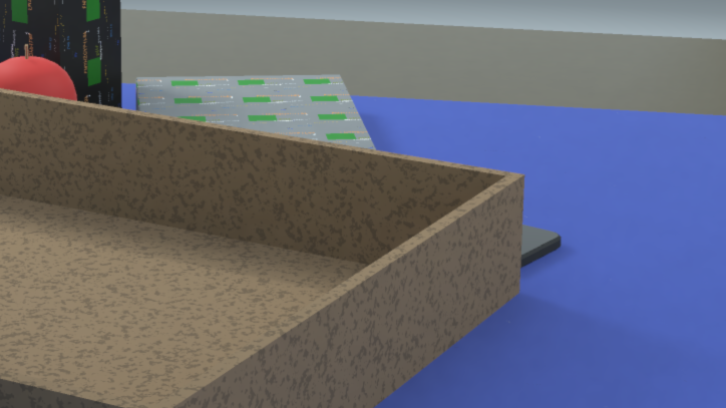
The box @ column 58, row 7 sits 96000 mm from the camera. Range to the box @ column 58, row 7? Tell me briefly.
It looks closer to 1498 mm, so I'd double-check that 96000 mm.
